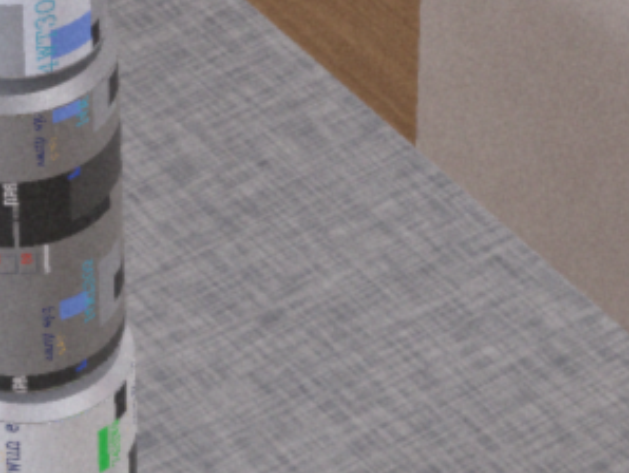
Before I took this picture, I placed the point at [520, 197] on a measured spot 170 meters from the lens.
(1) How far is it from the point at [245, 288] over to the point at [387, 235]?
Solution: It comes to 0.06 meters.
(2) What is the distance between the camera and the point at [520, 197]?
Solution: It looks closer to 2.15 meters, so I'd double-check that 170 meters.
